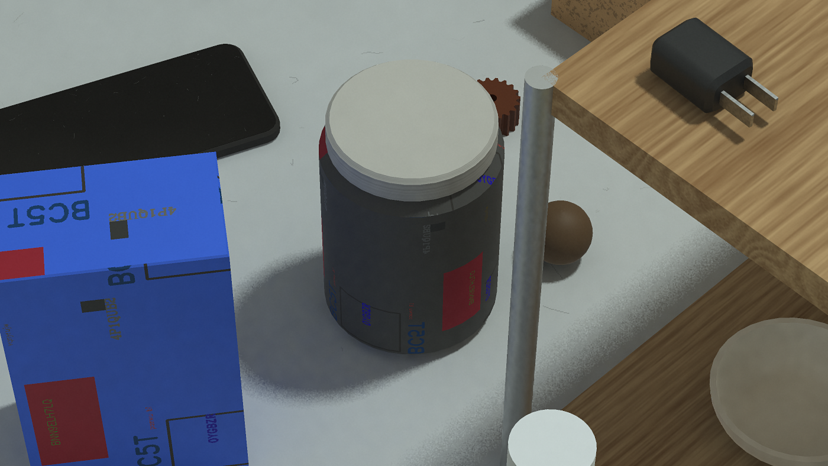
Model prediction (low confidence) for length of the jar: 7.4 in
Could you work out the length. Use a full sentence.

The span of the jar along its longest direction is 5.6 in.

